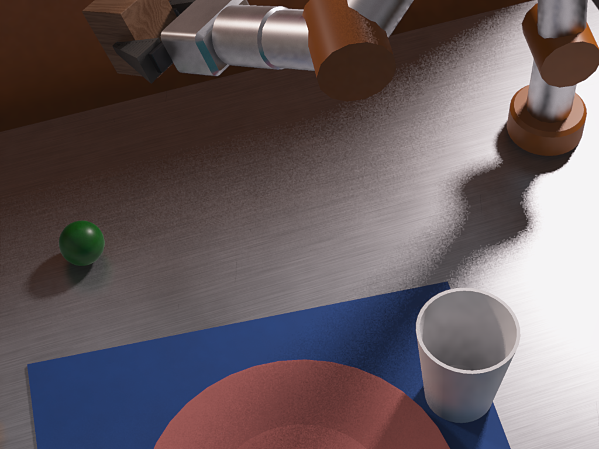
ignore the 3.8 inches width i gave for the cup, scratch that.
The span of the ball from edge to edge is 1.6 inches.
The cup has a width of 3.1 inches.
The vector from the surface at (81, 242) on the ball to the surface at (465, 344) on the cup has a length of 14.4 inches.
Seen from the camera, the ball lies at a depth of 48.7 inches.
